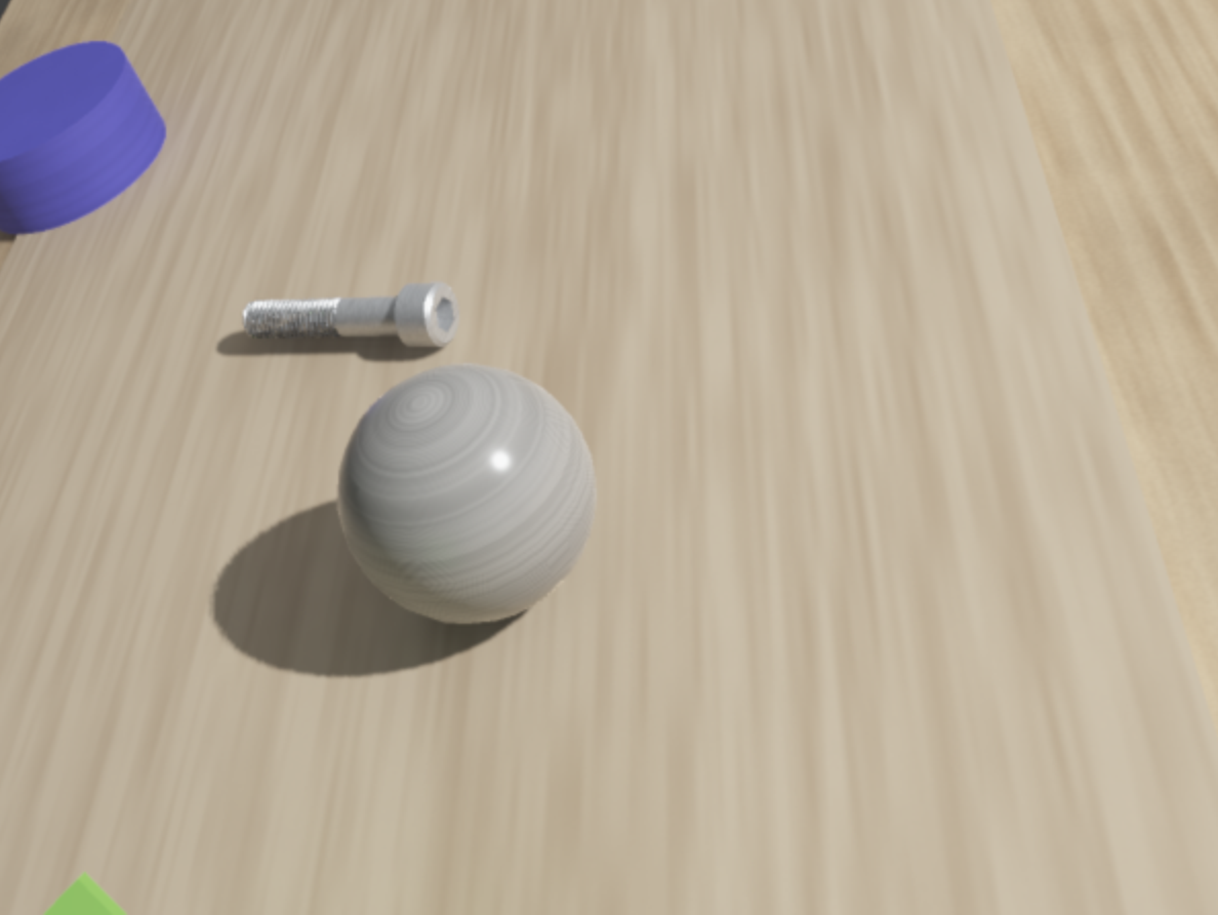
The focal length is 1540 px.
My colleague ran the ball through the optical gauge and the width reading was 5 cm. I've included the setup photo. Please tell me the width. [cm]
5

